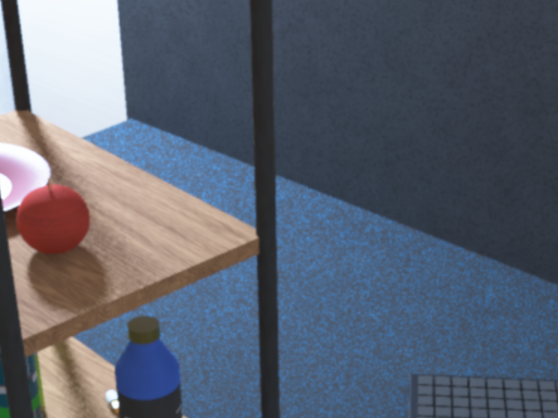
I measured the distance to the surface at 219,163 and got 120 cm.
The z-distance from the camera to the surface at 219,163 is 120 cm.
